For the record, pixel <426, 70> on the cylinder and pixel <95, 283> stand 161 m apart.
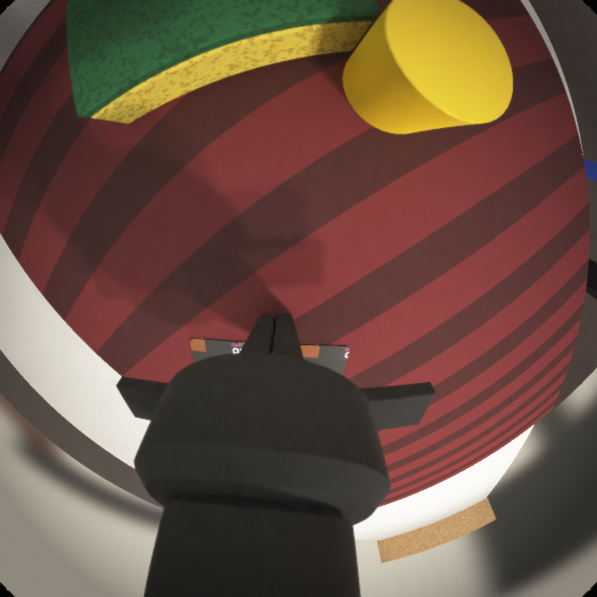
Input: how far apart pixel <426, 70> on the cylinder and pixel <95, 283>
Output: About 161 mm, going by the photo. Is 161 m a typo?
